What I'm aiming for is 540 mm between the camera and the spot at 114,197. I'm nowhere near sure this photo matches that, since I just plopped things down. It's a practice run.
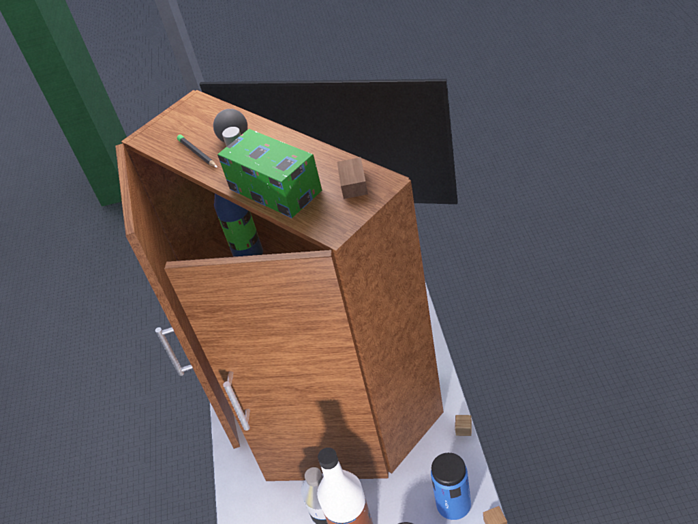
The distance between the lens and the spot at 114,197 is 3555 mm.
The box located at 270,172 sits 1144 mm from the camera.
